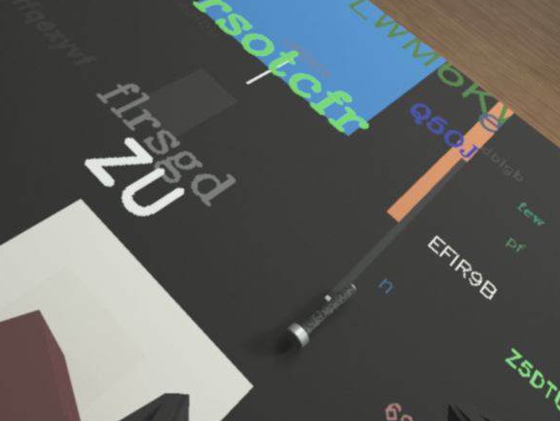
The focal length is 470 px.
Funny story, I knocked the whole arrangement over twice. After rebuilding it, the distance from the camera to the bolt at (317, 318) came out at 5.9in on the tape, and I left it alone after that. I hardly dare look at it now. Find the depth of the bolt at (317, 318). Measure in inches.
5.9in
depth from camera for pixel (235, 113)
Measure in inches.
Approx. 7.6in
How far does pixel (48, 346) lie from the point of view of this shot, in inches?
Approx. 3.9in
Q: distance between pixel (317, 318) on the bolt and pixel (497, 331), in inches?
Approx. 2.8in
